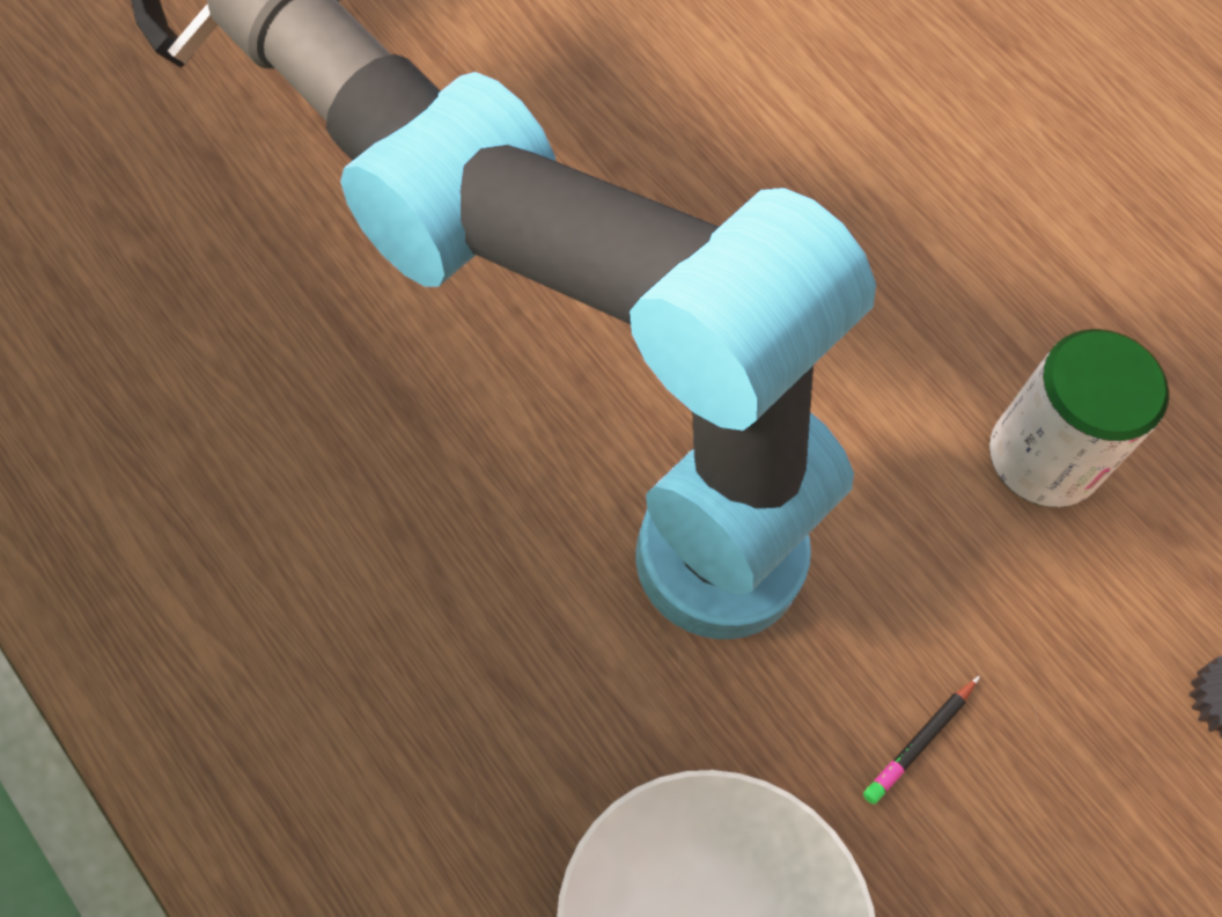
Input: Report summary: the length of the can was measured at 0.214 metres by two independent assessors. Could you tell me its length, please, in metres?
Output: 0.214 metres end to end.
